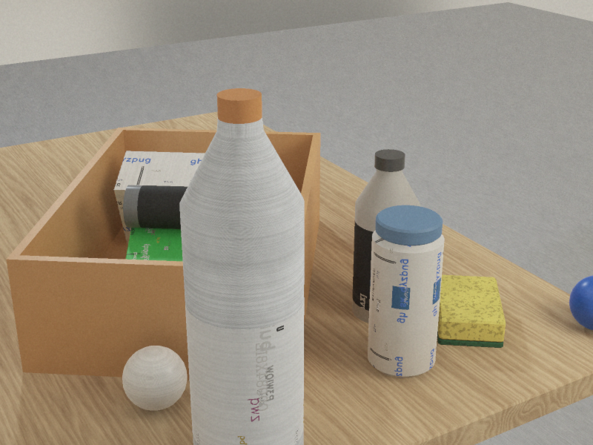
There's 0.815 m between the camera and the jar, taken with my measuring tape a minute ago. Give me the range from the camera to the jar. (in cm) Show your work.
Depth = 81.5 cm (given)
Answer: 81.5 cm
